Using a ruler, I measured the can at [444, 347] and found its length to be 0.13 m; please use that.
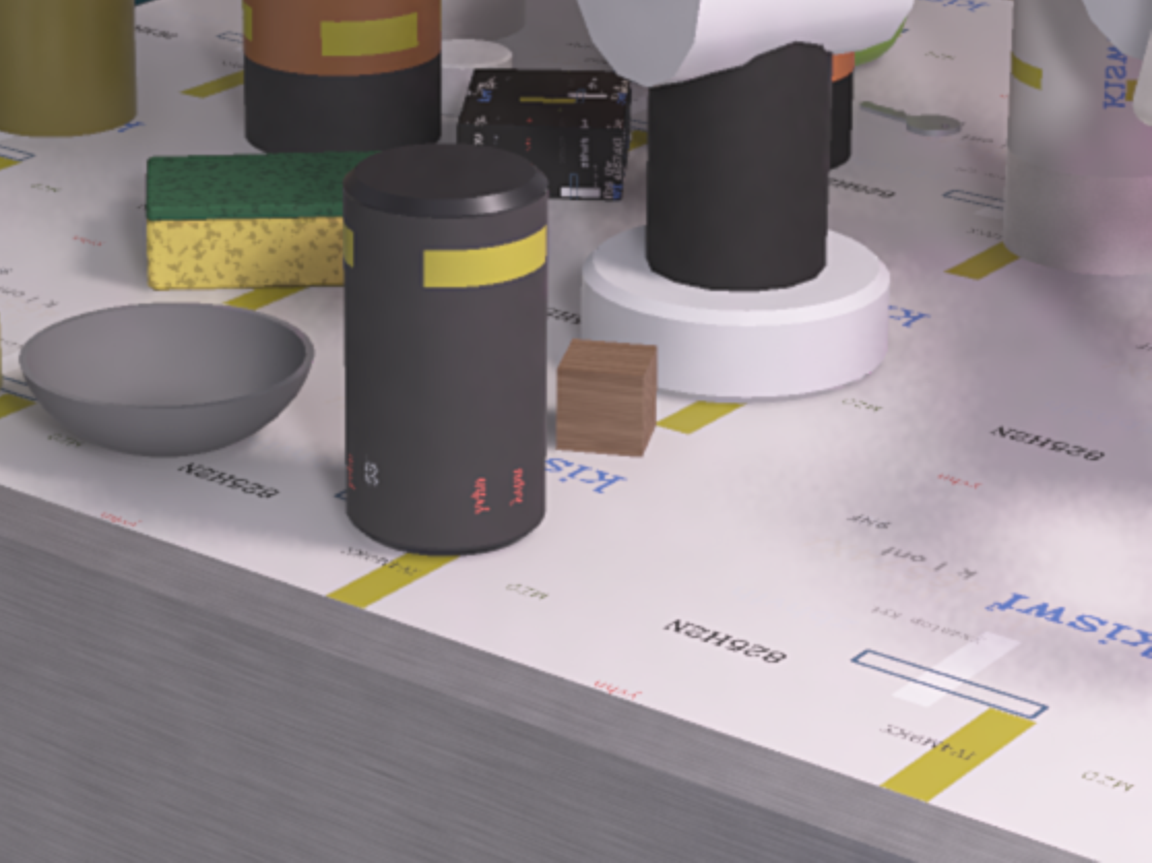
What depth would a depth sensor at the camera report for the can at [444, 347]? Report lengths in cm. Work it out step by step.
Real size ~ 13.0 cm (as stated)
Edge pixels: (445, 143), (445, 556)
Size in pixels = 556 - 143 = 413 px
Focal length ~ 3570 px
Depth = focal length * real size / size in pixels = 3570 * 13.0 / 413 = 112.4 cm
